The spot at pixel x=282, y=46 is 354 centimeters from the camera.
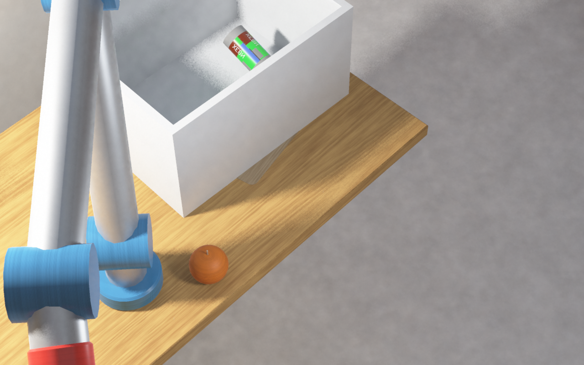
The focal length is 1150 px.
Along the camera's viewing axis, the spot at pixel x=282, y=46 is 354 centimeters out.
